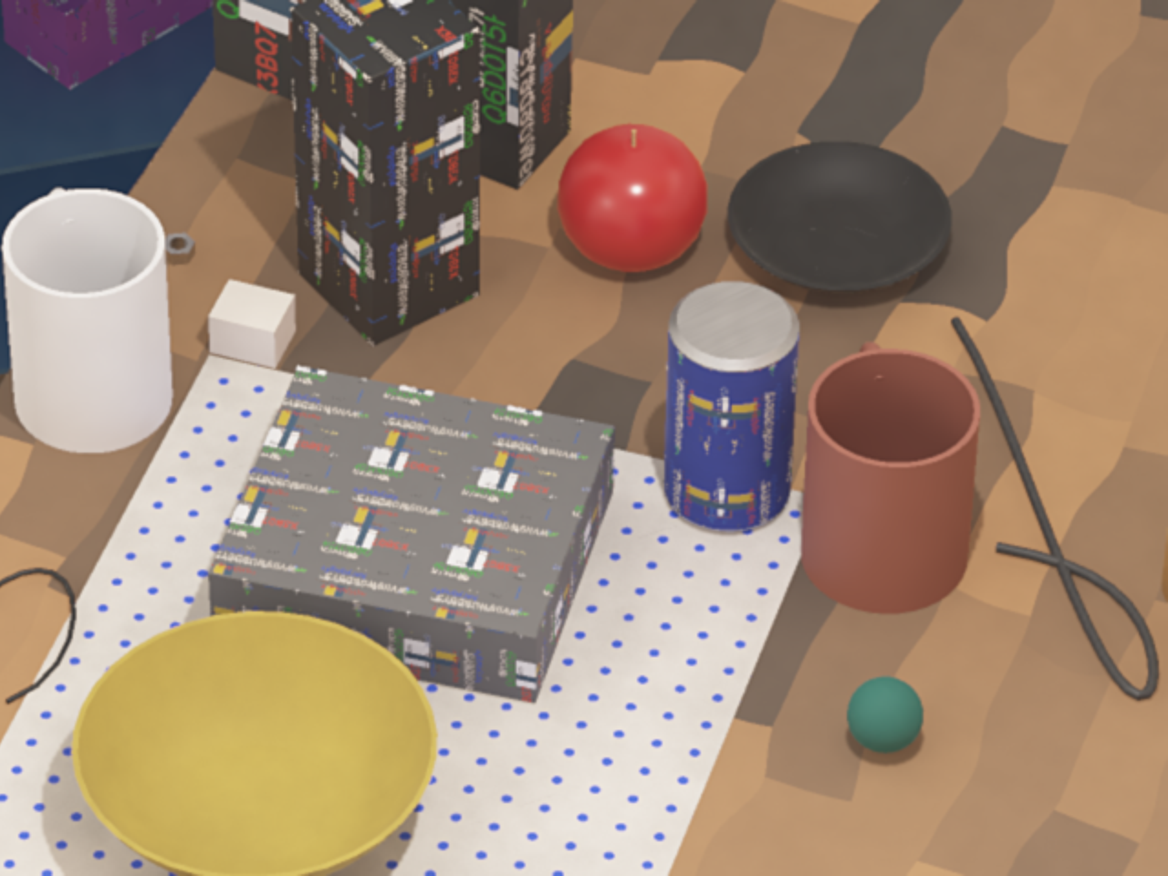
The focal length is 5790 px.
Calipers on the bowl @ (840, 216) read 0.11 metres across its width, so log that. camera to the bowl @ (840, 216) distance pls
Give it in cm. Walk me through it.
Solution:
Actual size = 11.0 cm (given)
Opposite edges: (729, 217), (949, 217)
Size in the image = 949 - 729 = 220 px
Distance = focal length * actual size / size in the image = 5790 * 11.0 / 220 = 289.5 cm
